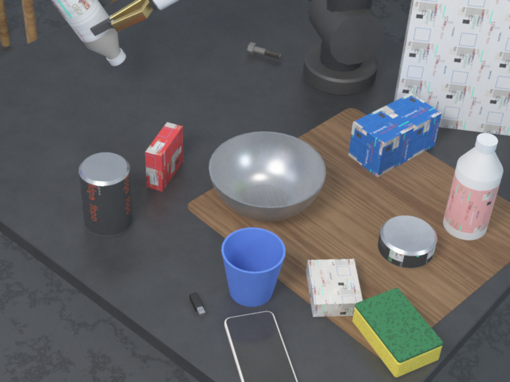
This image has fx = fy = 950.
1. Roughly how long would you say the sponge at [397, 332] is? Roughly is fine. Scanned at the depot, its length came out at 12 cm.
12 cm.
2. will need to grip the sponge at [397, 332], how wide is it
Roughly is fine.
Roughly 8 cm.
